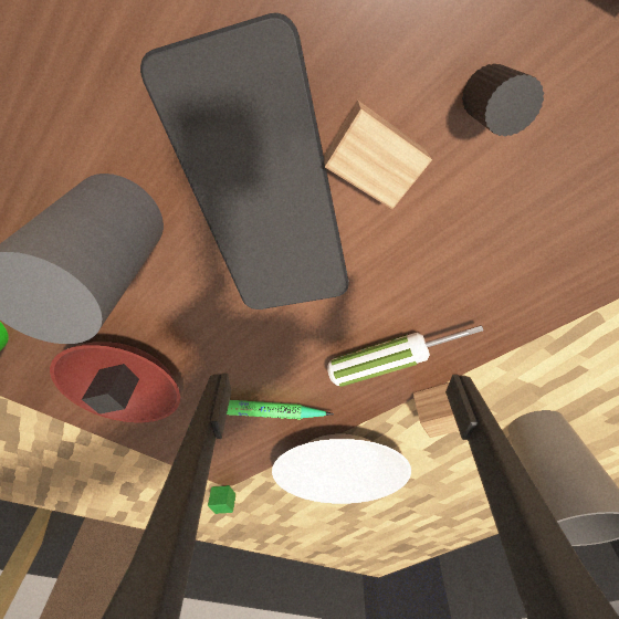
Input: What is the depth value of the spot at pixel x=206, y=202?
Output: 0.196 metres
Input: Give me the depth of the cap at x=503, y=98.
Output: 0.141 metres
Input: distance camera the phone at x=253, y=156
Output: 0.18 metres
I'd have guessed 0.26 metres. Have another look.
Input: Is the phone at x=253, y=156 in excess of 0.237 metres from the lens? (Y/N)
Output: N
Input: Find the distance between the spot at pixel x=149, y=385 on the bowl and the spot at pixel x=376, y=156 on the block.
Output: 0.258 metres
